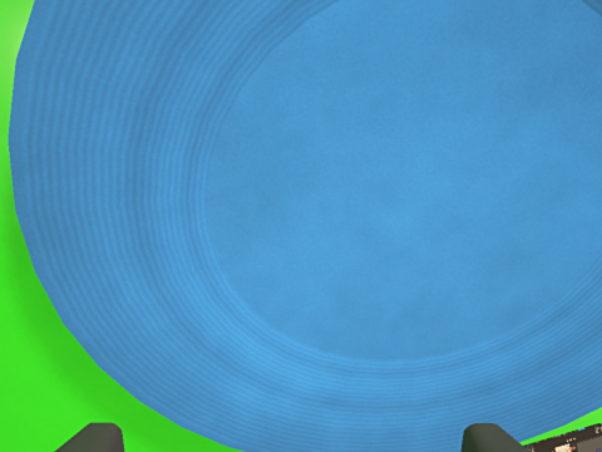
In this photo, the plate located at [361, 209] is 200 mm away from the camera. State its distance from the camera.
200 mm
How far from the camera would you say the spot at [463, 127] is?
186 mm
